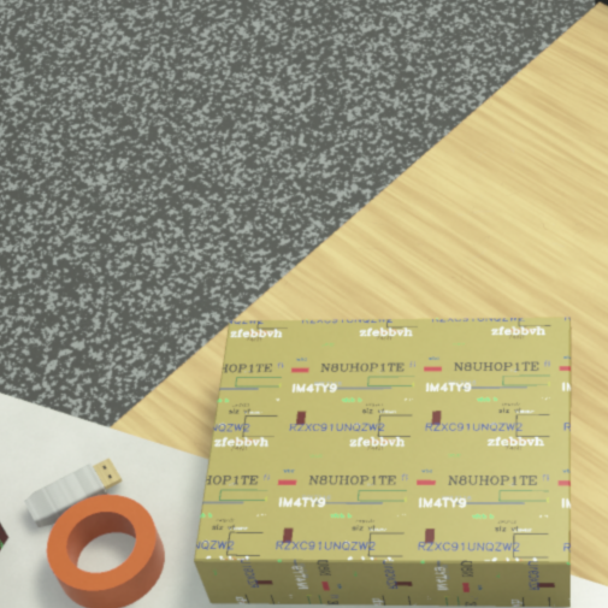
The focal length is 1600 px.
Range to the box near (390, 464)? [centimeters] 71 centimetres
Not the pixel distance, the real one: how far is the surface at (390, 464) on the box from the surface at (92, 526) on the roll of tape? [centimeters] 14 centimetres
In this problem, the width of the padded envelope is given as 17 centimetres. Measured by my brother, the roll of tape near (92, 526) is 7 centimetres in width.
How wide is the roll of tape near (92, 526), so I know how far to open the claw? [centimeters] 7 centimetres
